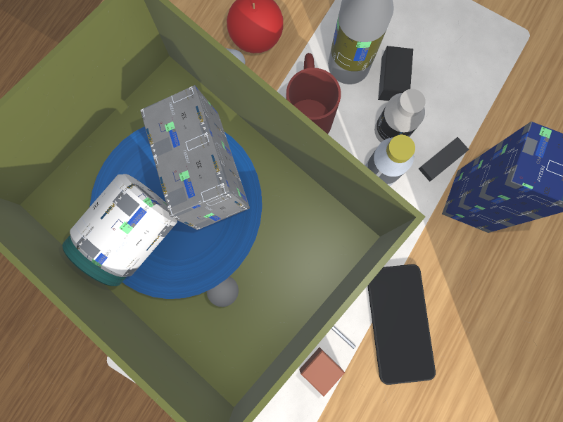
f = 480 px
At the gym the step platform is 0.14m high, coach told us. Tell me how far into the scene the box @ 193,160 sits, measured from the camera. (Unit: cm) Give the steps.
True span: about 15.2 cm
Edges: (171, 96), (213, 222)
Apparent span = sqrt((213 - 171)^2 + (222 - 96)^2) = 133 px
Depth = focal length * true span / apparent span = 480 * 15.2 / 133 = 54.9 cm
